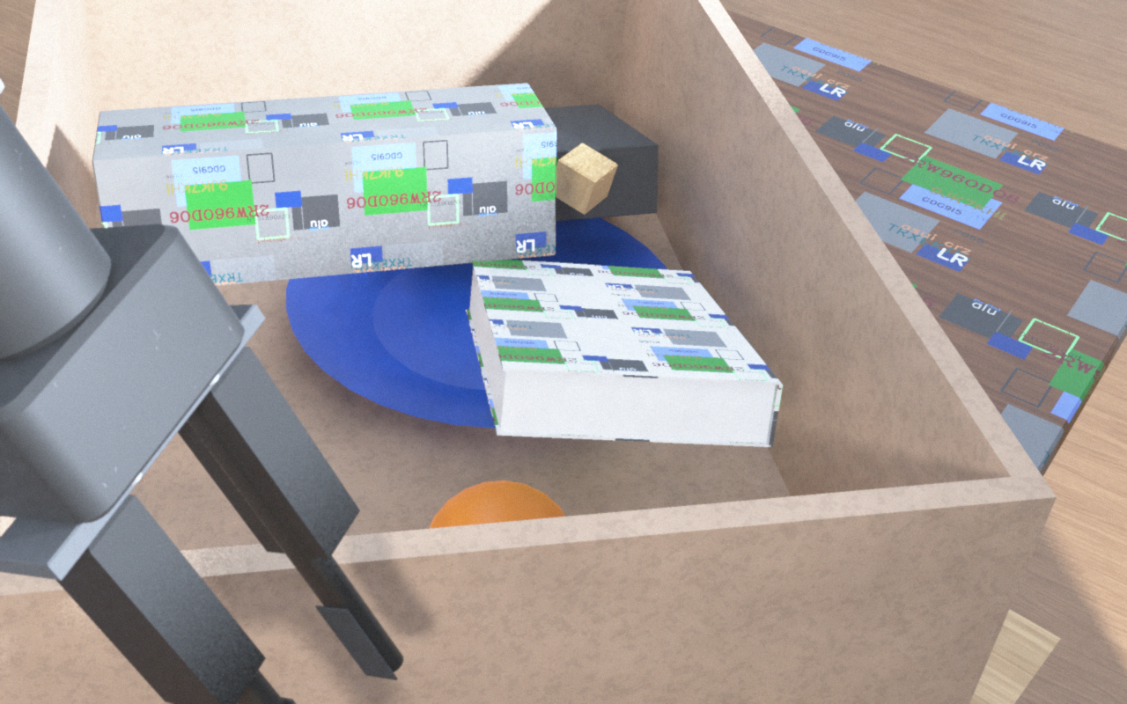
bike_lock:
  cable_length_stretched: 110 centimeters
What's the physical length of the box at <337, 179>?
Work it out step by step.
Distance ≈ 69.5 cm
Edges: (99, 202), (555, 172)
Size in pixels = sqrt((555 - 99)^2 + (202 - 172)^2) = 457 px
Focal length ≈ 1420 px
Physical size = distance * size in pixels / focal length = 69.5 * 457 / 1420 = 22.4 cm
